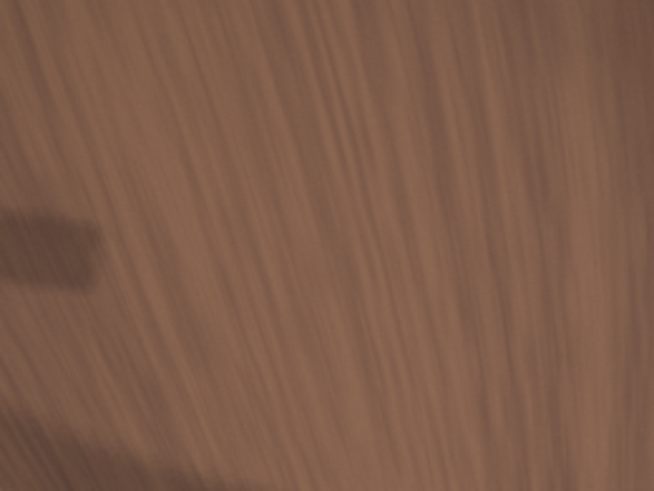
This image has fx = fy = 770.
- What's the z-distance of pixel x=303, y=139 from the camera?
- 10.6 inches.
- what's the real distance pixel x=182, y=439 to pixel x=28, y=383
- 3.1 inches.
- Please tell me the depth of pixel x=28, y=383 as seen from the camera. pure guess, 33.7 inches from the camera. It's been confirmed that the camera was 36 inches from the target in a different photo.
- 13.6 inches.
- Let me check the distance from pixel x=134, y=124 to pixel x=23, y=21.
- 2.3 inches.
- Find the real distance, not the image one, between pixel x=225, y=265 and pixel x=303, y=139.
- 2.4 inches.
